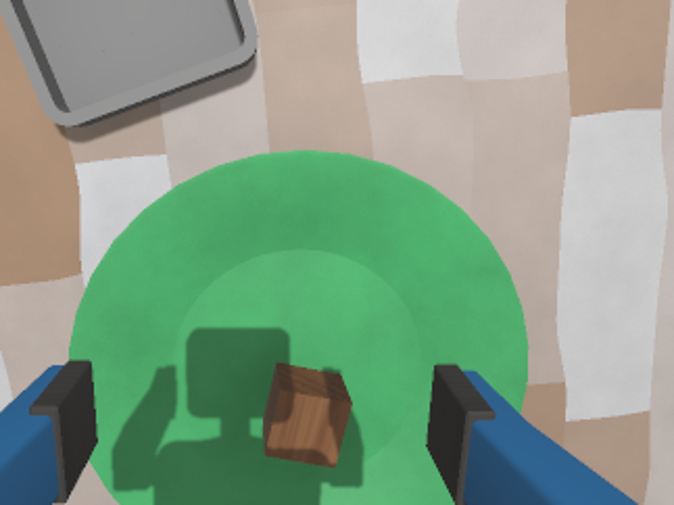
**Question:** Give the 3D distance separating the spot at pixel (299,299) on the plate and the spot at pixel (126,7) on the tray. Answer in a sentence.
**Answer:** The distance from the spot at pixel (299,299) on the plate to the spot at pixel (126,7) on the tray is 0.164 m.

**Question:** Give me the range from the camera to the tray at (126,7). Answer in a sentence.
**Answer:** Along the camera's viewing axis, the tray at (126,7) is 0.275 m out.

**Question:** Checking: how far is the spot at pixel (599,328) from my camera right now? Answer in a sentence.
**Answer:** Seen from the camera, the spot at pixel (599,328) lies at a depth of 0.348 m.

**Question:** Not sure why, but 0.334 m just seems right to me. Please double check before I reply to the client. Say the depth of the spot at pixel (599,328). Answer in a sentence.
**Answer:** Measured from the camera, the spot at pixel (599,328) is 0.348 m away.

